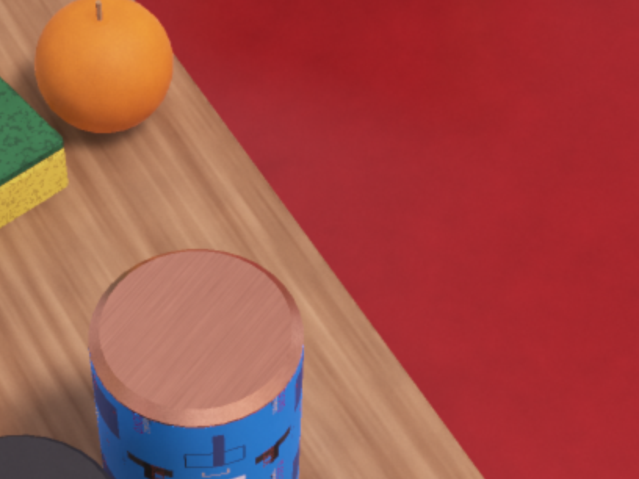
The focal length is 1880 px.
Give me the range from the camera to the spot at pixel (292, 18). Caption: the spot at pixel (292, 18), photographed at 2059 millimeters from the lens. 2059 millimeters
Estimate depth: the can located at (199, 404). 626 millimeters
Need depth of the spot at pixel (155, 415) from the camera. 626 millimeters
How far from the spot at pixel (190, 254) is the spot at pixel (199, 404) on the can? 63 millimeters
